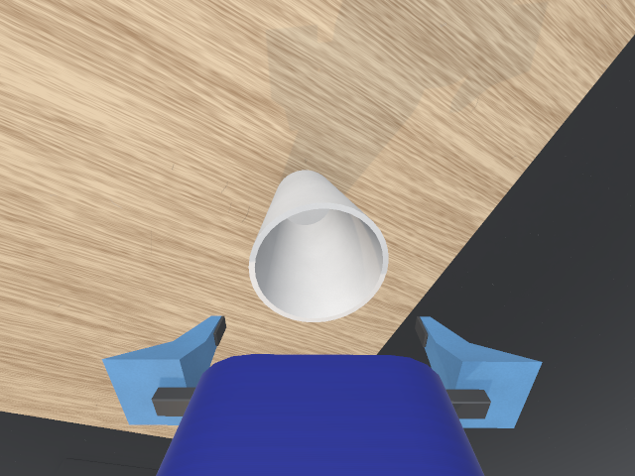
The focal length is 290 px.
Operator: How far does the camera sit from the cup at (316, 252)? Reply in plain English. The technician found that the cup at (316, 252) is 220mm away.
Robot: Measured from the camera, the cup at (316, 252) is 220mm away.
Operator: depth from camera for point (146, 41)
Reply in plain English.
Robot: Measured from the camera, point (146, 41) is 188mm away.
